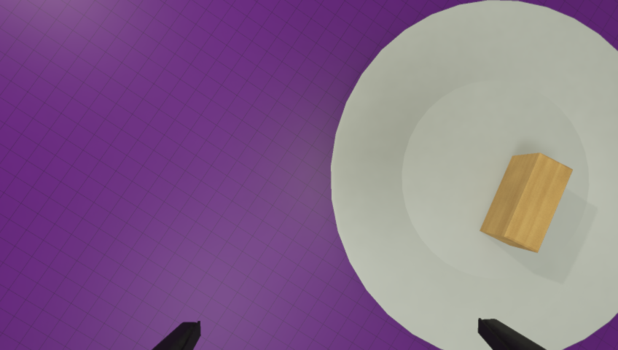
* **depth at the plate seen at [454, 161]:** 271mm.
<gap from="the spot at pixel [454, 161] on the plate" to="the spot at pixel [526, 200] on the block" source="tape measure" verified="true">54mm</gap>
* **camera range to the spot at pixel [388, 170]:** 264mm.
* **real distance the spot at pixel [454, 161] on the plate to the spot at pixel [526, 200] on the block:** 54mm.
